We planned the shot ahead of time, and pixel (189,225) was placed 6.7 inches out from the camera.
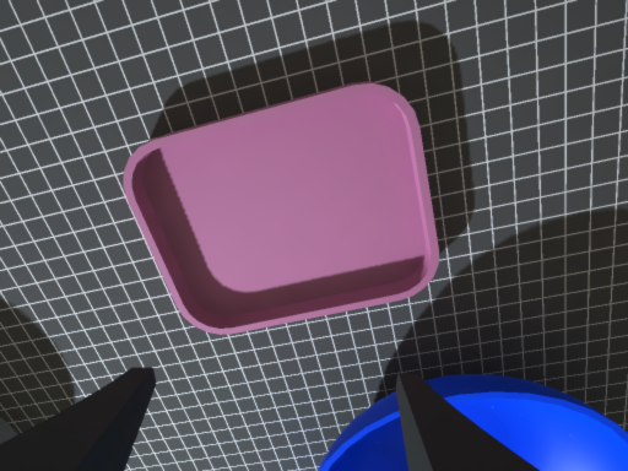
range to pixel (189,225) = 6.7 inches.
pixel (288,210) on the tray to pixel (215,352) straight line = 3.4 inches.
